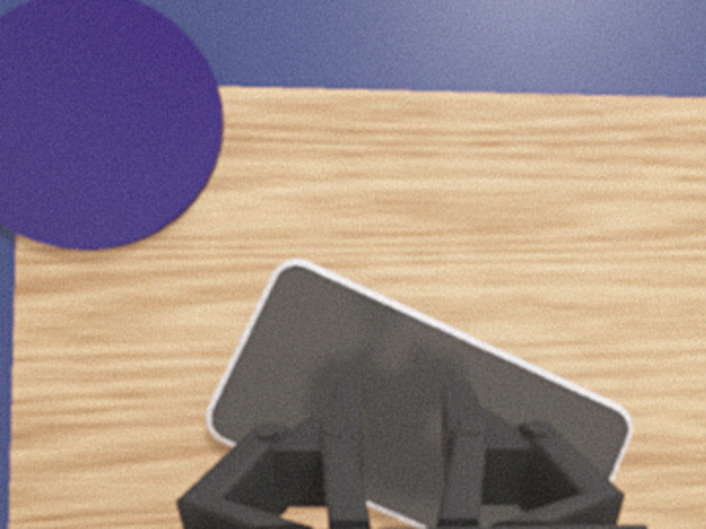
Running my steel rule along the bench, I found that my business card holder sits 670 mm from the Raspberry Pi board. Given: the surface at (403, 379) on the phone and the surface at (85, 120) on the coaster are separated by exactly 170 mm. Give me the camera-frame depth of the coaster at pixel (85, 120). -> It's 246 mm away.
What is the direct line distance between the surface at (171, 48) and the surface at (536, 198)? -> It comes to 169 mm.
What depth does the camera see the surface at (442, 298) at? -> It's 236 mm away.
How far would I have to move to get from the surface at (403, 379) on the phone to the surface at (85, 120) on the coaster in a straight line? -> 170 mm
